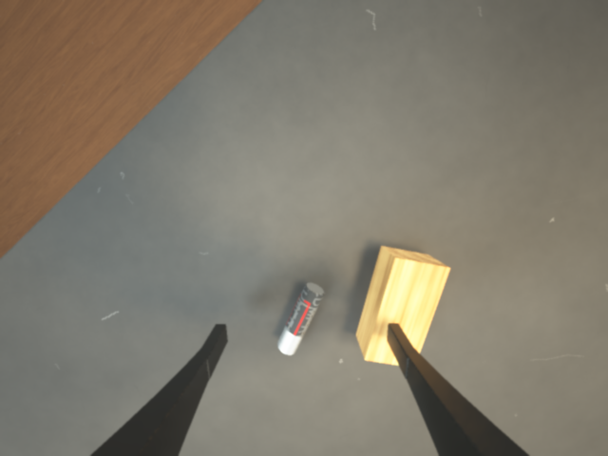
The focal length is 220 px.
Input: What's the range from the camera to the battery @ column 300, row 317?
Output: Its depth is about 145 mm.
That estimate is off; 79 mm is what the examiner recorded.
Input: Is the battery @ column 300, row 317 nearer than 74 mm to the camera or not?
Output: no
